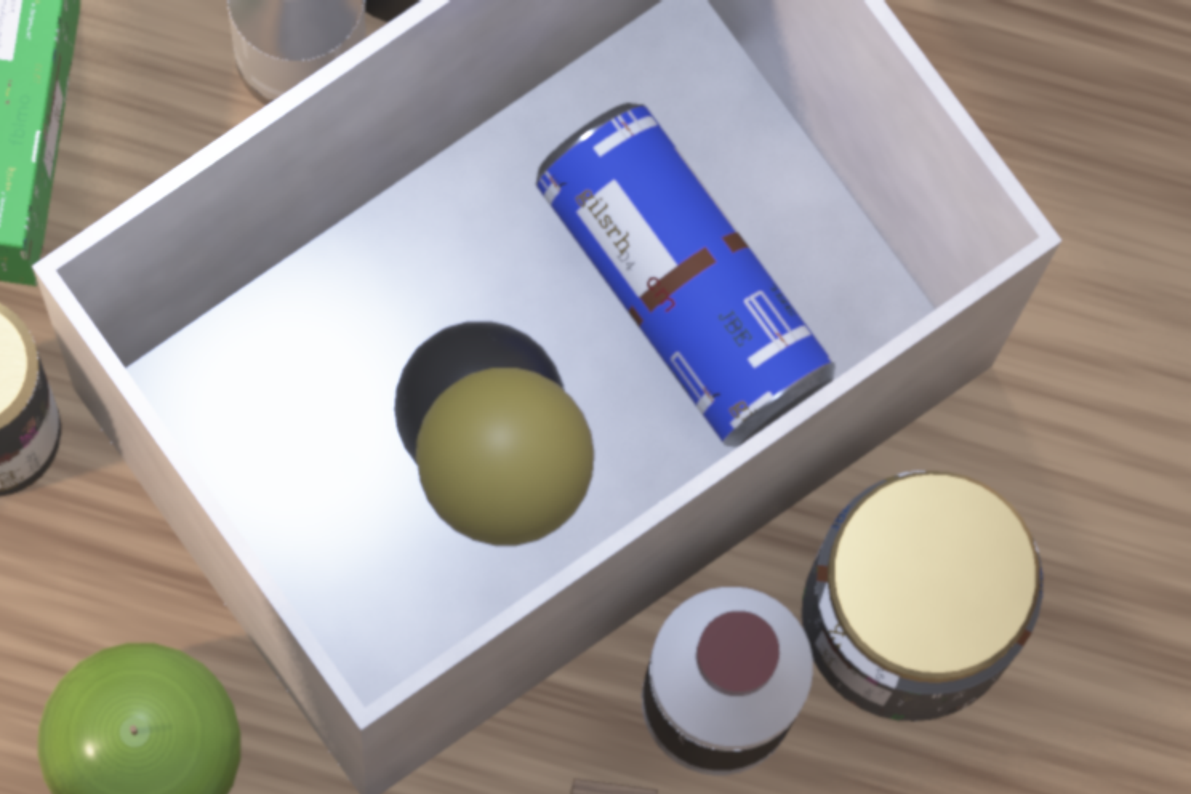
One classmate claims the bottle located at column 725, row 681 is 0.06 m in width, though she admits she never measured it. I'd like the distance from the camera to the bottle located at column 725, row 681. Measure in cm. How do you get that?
Real span ≈ 5.9 cm
Opposite edges: (654, 646), (796, 716)
Apparent span = √((796 − 654)² + (716 − 646)²) = 158 px
Focal length ≈ 5120 px
Distance = focal length × real span ÷ apparent span = 5120 × 5.9 ÷ 158 = 191.2 cm
